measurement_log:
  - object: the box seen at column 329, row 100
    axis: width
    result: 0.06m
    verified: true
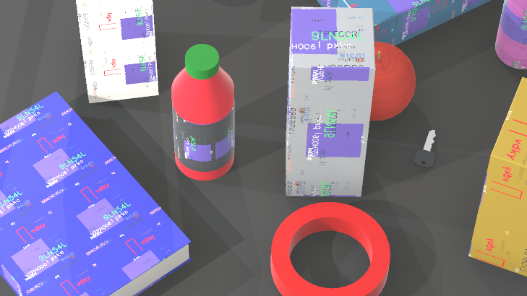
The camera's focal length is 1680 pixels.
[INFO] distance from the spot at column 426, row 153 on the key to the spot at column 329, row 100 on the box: 0.16m
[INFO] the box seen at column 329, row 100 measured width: 0.06m
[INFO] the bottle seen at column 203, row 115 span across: 0.05m
